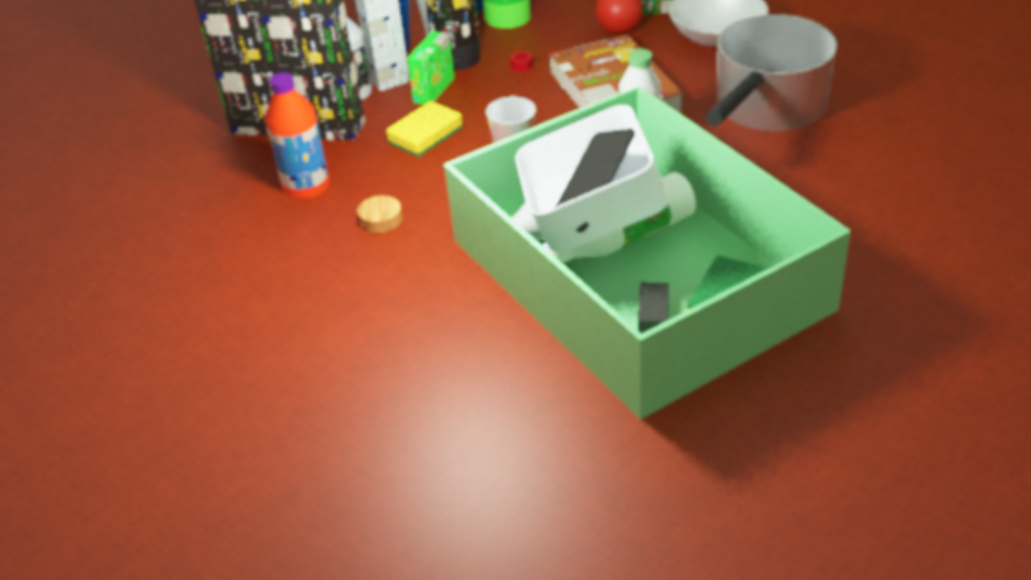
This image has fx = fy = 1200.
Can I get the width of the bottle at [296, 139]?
It measures about 0.06 m.
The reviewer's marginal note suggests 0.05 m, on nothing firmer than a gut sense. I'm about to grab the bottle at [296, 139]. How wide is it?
Somewhere near 0.06 m.
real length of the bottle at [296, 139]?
It's about 0.17 m long.
